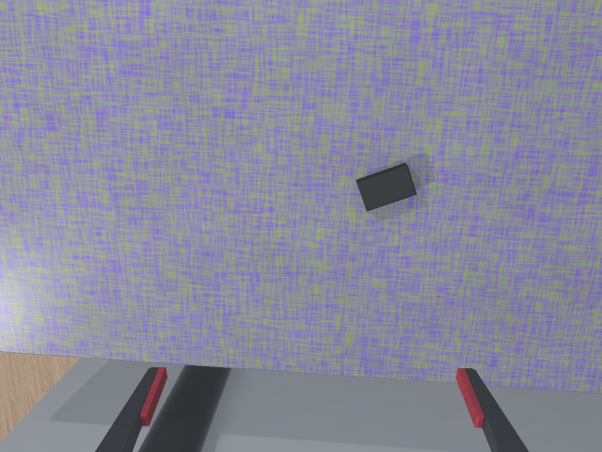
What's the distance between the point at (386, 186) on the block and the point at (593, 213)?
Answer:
157 mm.
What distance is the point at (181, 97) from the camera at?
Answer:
356 mm.
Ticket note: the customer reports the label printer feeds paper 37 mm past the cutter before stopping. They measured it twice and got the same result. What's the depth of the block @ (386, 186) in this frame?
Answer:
350 mm.
